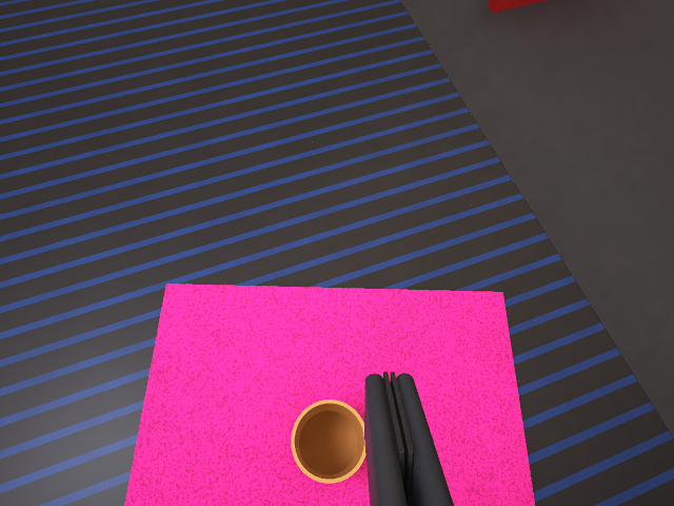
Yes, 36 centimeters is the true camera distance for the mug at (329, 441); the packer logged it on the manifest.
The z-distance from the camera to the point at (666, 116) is 121 centimeters.
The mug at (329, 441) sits 36 centimeters from the camera.
